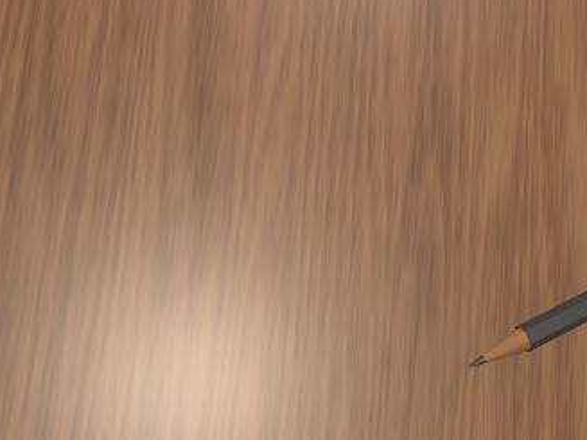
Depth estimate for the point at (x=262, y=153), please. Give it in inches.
9.9 inches
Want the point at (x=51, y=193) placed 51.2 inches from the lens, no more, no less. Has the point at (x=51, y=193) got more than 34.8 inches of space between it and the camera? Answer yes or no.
No
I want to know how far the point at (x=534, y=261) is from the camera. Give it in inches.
10.4 inches
